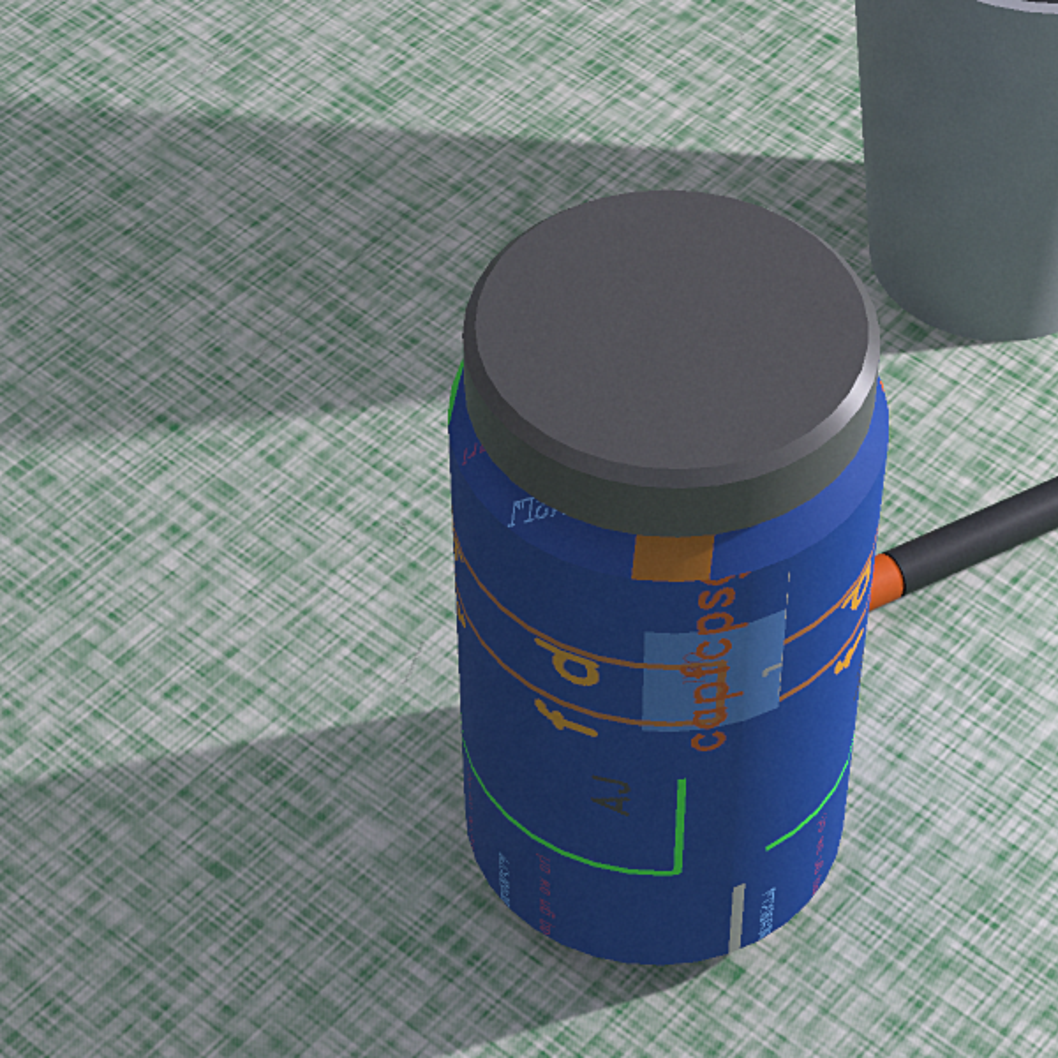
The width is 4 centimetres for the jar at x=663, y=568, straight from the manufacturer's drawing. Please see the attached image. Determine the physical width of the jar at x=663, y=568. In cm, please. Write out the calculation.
Actual span = 4.0 cm (given)
So the width is 4.0 cm.
